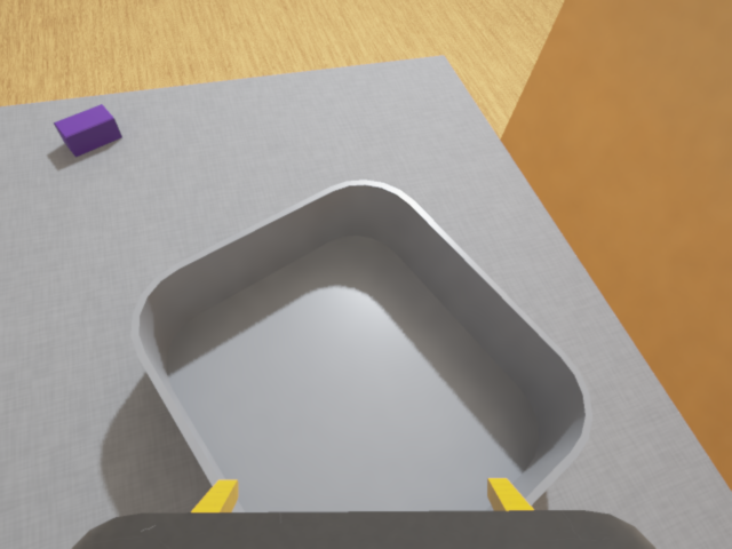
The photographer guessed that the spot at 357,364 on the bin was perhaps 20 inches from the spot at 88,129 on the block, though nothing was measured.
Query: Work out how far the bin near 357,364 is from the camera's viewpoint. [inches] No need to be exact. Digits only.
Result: 18
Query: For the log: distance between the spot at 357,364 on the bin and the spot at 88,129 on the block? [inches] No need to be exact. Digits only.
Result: 16
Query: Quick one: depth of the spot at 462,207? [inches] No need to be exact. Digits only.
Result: 23
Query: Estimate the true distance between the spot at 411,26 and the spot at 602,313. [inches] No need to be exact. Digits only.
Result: 84
